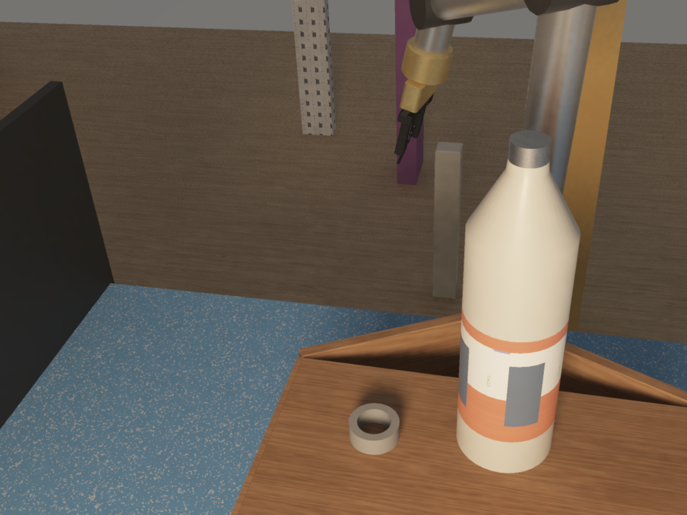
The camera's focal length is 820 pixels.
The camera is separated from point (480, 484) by 72.9 cm.
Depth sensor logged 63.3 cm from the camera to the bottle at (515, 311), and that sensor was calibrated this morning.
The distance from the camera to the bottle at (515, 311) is 63.3 cm.
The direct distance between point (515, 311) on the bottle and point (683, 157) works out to 335 cm.
